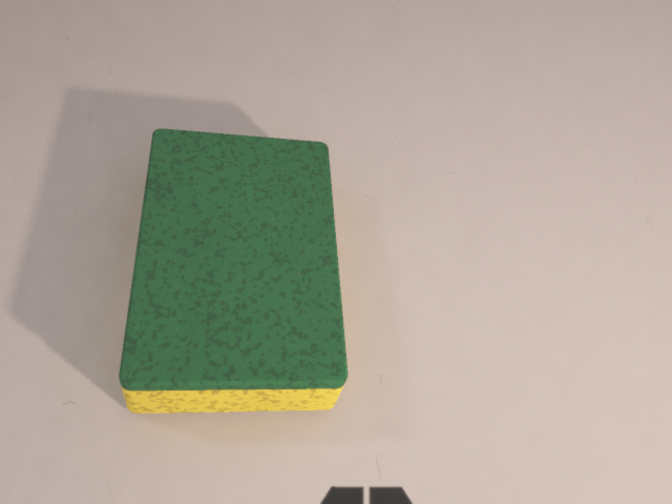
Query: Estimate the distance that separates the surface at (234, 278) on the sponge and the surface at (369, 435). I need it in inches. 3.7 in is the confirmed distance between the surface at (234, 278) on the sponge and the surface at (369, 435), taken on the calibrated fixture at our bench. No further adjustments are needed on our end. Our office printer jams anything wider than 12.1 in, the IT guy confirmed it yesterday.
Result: 3.7 in
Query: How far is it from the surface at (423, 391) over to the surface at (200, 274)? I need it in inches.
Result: 4.7 in
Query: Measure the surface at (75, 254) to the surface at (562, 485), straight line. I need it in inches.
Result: 10.2 in
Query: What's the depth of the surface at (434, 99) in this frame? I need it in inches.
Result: 16.5 in
